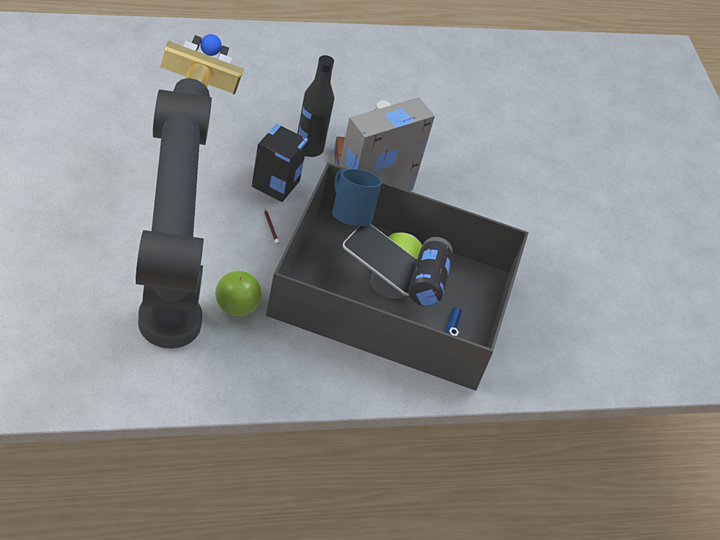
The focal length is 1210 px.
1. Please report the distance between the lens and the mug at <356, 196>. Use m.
about 2.17 meters
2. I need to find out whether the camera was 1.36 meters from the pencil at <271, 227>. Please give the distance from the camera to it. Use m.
about 2.31 meters
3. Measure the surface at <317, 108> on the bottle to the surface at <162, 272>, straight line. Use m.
about 0.68 meters
